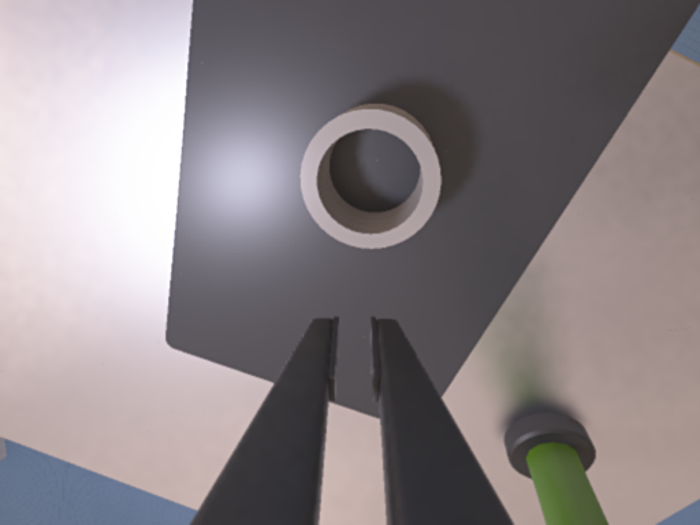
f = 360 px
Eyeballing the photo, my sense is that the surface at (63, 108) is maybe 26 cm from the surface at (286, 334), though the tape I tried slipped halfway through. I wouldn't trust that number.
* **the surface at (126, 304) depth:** 41.2 cm
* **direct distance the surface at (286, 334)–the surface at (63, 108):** 29 cm
